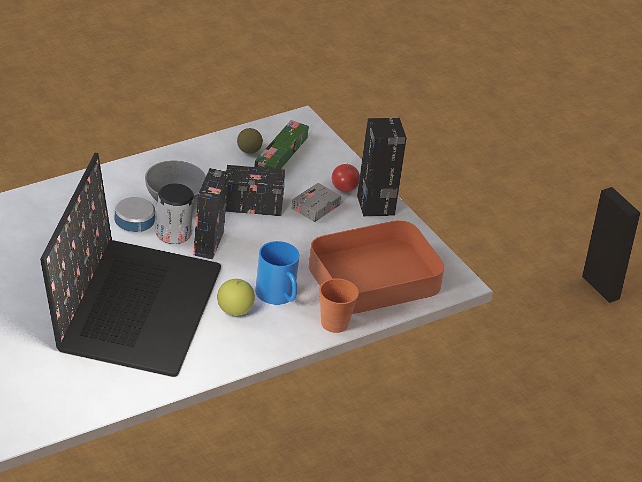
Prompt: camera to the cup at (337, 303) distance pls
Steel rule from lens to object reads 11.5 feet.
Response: 11.5 feet

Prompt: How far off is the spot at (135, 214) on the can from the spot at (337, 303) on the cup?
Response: 1.3 feet

